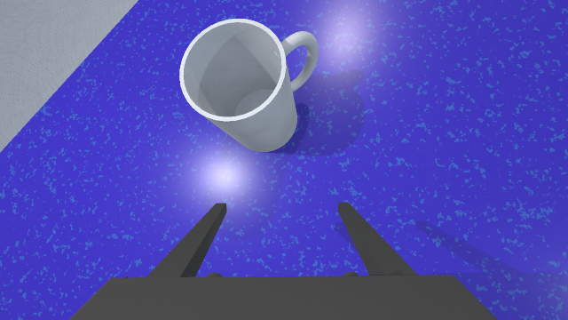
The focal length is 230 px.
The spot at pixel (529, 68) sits 242 mm from the camera.
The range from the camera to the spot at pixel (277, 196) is 254 mm.
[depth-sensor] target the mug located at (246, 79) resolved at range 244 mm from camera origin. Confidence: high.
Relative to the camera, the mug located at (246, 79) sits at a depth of 244 mm.
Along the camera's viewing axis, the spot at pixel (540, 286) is 212 mm out.
